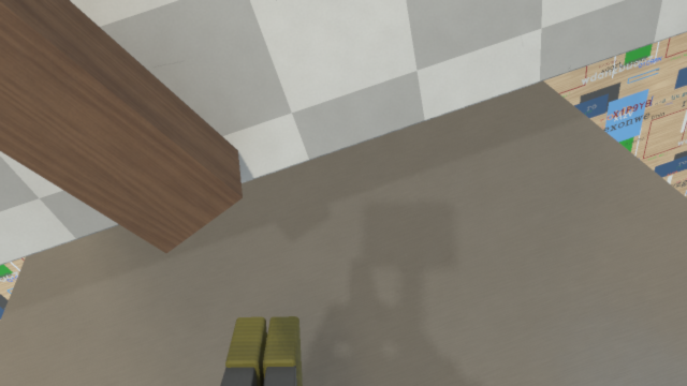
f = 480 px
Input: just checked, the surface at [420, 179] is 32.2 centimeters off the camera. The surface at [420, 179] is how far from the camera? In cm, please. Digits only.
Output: 32.2
